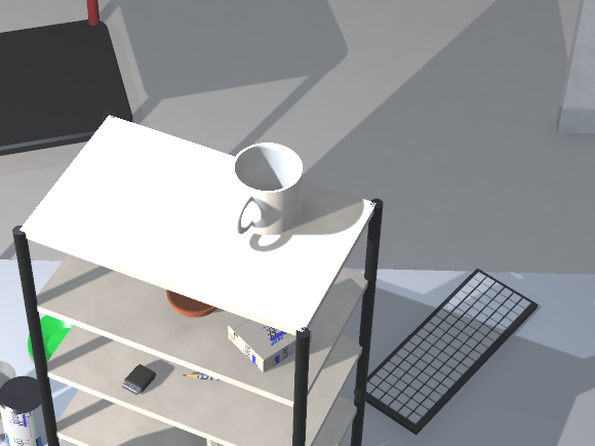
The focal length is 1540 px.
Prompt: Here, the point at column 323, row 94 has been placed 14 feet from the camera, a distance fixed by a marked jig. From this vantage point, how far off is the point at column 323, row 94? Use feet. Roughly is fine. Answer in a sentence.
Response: The depth is 14 feet.

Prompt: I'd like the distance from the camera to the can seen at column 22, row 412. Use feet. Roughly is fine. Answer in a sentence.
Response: That's 8 feet.

